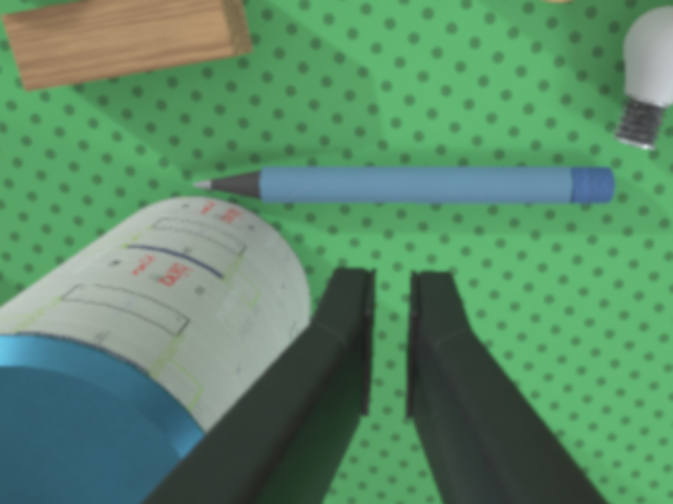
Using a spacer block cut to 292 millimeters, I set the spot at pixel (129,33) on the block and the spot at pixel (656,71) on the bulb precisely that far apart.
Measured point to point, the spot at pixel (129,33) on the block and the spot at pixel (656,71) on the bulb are 292 millimeters apart.
